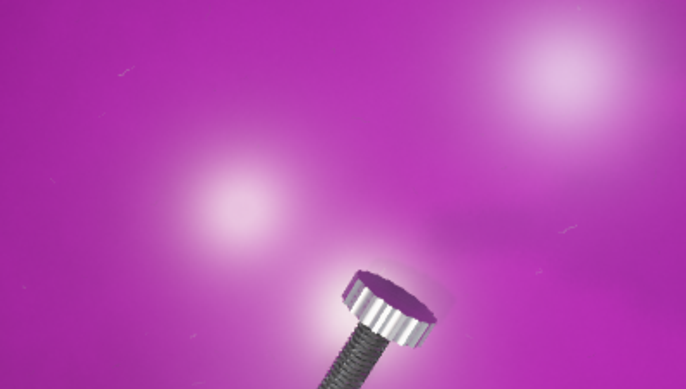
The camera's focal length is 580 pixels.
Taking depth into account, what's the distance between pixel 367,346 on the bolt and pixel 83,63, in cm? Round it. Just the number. 18
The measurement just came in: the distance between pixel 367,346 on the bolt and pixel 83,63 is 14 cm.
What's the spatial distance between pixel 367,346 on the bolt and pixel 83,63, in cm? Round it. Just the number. 14
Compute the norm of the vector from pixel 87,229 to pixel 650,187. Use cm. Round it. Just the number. 20
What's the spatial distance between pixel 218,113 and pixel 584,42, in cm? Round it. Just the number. 12
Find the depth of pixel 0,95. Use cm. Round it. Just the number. 20
